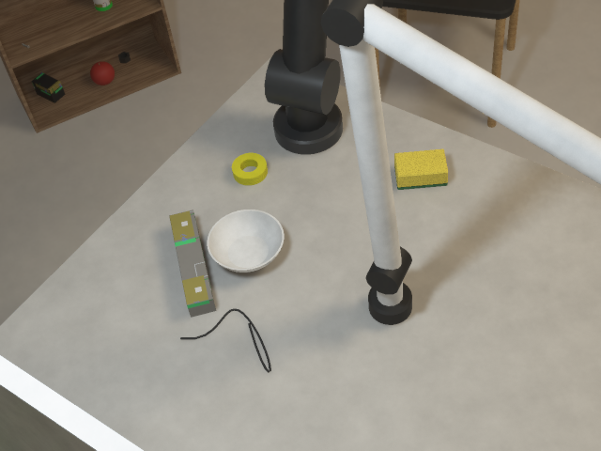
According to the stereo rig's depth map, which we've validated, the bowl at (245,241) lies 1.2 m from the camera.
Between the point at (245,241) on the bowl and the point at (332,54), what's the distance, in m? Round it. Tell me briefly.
1.4 m
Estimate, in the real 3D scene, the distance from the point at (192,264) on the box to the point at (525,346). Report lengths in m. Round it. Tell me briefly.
I get 0.4 m.
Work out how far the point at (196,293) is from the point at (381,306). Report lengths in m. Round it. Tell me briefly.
I get 0.2 m.
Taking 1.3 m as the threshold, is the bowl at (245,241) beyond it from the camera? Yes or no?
no
